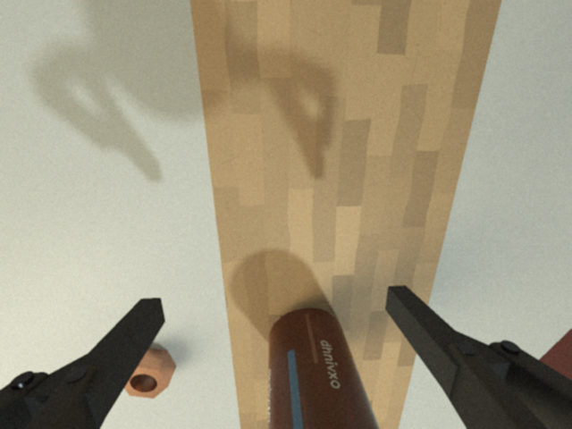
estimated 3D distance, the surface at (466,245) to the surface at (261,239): 19 cm
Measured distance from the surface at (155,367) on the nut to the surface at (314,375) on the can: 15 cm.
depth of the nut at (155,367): 20 cm
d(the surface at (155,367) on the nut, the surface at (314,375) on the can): 15 cm
